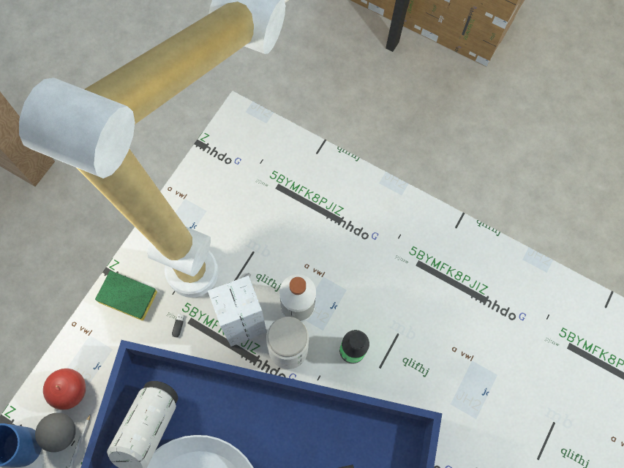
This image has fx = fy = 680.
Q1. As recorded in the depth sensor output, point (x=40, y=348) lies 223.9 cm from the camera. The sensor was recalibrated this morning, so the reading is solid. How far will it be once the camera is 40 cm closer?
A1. That would be 183.9 cm.

